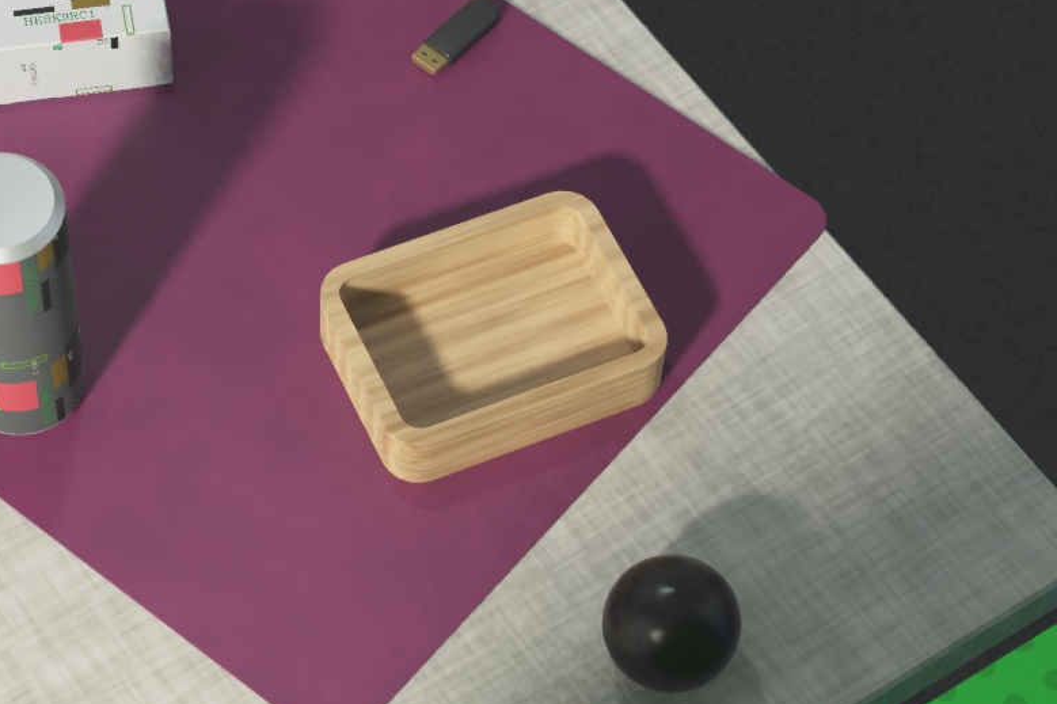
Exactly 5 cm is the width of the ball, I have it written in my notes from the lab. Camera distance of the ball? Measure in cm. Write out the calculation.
Actual span ≈ 5.0 cm (given)
Opposite edges: (622, 672), (720, 574)
Span in pixels = √((720 − 622)² + (672 − 574)²) = 139 px
Focal length ≈ 3100 px
Distance = focal length × actual span / span in pixels = 3100 × 5.0 / 139 = 111.5 cm
